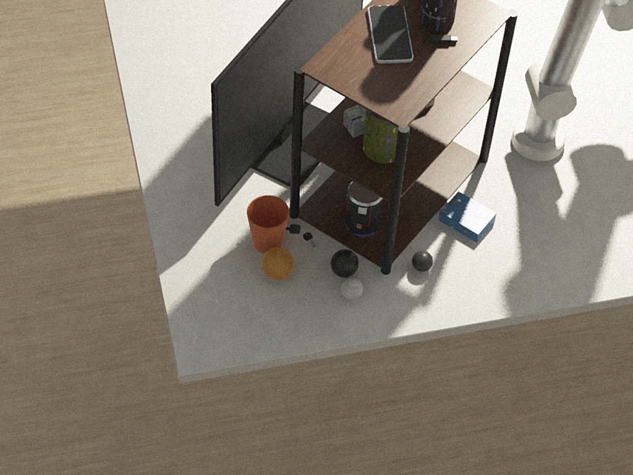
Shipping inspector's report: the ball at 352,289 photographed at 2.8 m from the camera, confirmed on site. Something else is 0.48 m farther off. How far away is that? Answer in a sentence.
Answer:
Going by the figure you gave, it's 3.28 m.
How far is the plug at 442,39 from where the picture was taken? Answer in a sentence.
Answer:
The distance from the camera to the plug at 442,39 is 2.65 m.
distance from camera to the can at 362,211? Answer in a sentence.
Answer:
The distance from the camera to the can at 362,211 is 2.85 m.
